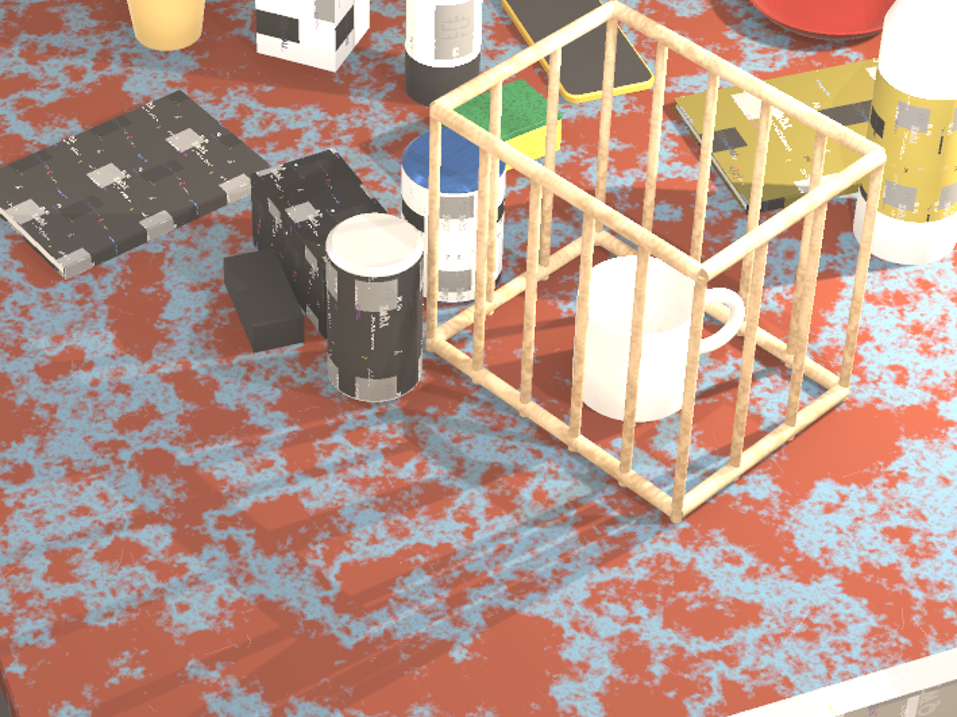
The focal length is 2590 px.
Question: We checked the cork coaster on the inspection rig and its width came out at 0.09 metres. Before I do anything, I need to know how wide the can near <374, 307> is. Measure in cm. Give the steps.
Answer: Distance ≈ 175.8 cm
Opposite edges: (327, 307), (421, 307)
Apparent size = 421 - 327 = 94 px
Real size = distance × apparent size / focal length = 175.8 × 94 / 2590 = 6.4 cm
